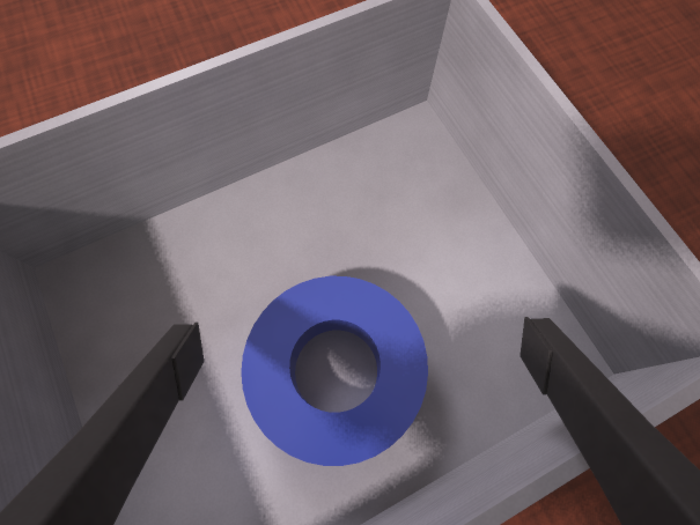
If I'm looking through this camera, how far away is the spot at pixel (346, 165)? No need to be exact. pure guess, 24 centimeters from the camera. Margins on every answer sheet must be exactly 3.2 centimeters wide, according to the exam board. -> The camera is 21 centimeters from the spot at pixel (346, 165).
